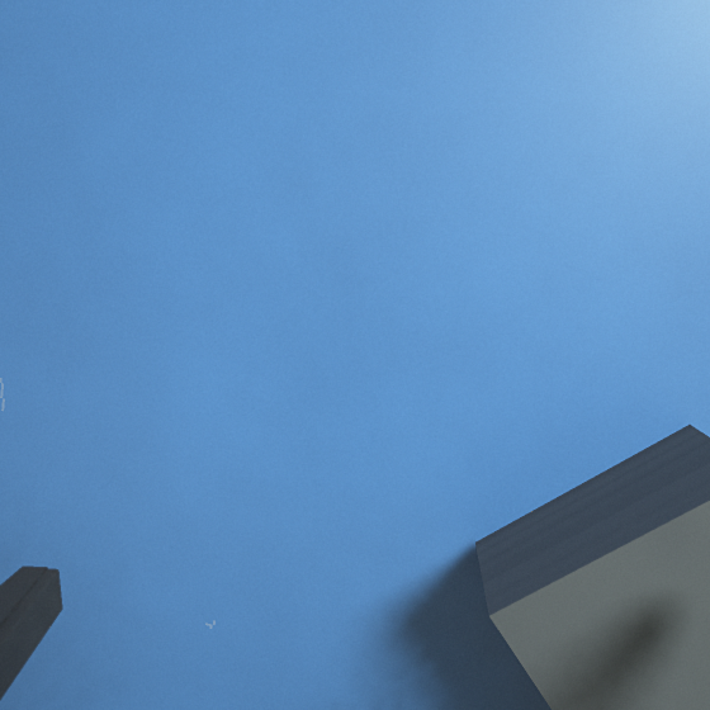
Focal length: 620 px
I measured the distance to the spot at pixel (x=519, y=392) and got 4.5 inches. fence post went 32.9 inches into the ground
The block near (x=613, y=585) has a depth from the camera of 3.7 inches.
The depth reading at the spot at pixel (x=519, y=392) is 4.5 inches.
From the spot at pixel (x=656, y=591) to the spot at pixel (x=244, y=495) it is 2.9 inches.
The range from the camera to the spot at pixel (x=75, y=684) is 5.3 inches.
